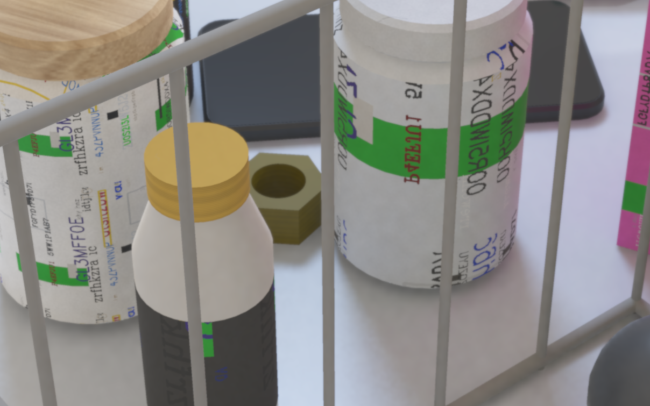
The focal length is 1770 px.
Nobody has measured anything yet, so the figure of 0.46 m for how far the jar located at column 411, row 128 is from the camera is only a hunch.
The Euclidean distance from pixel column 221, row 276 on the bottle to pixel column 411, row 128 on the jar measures 0.1 m.
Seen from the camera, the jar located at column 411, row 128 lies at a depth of 0.58 m.
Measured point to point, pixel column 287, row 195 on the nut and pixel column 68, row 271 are 0.11 m apart.
